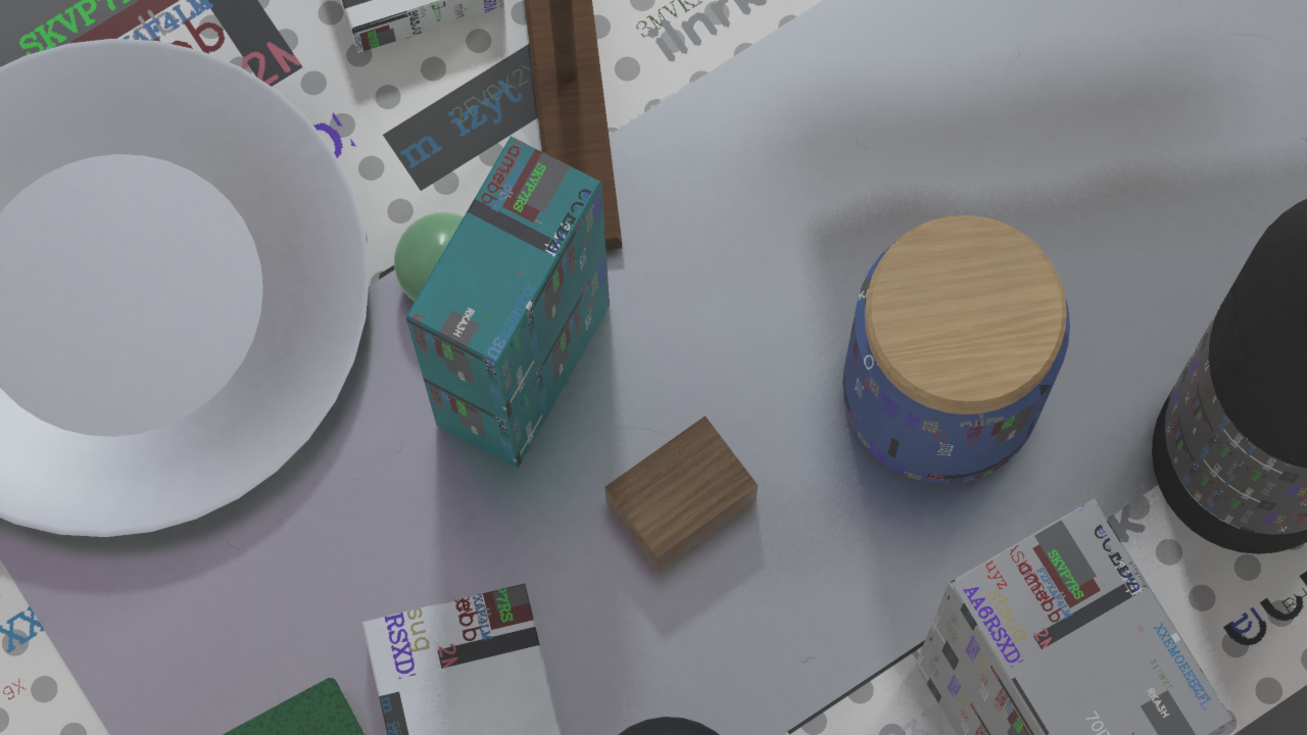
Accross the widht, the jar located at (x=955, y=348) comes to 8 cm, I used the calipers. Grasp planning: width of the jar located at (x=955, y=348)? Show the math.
True size ~ 8.0 cm (your figure)
Answer: 8.0 cm
